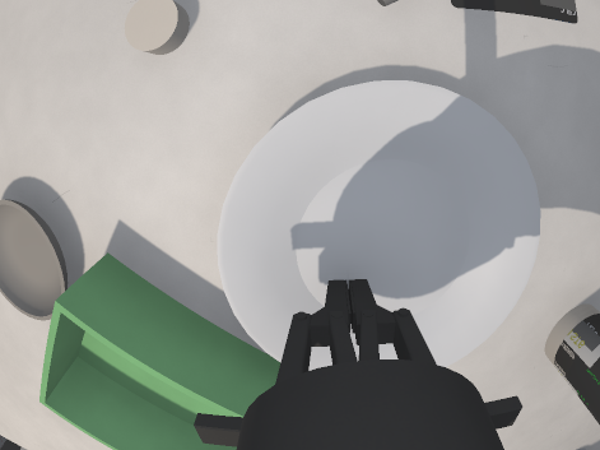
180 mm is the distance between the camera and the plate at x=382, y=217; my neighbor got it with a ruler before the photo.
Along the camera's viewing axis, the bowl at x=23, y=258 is 197 mm out.
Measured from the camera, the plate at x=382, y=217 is 180 mm away.
